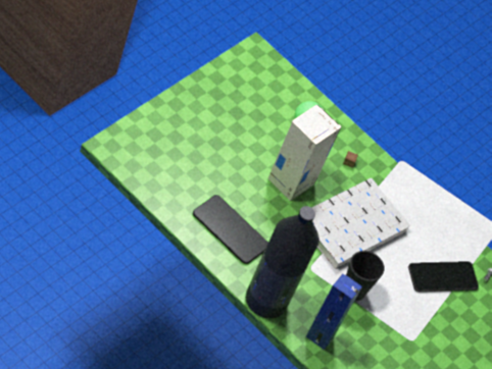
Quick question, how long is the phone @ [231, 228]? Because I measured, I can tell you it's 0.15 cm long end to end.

About 0.15 meters, going by the photo. Is 0.15 cm a typo?

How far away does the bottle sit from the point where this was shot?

approx. 3.35 meters

